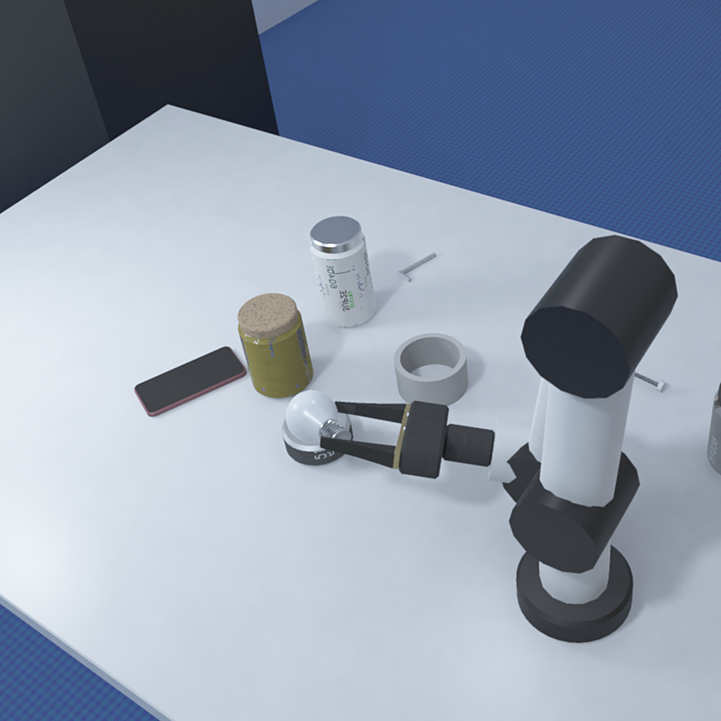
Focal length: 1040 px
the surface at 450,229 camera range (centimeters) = 159
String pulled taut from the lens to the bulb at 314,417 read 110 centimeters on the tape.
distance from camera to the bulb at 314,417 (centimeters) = 110
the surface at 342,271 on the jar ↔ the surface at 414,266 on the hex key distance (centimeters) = 18
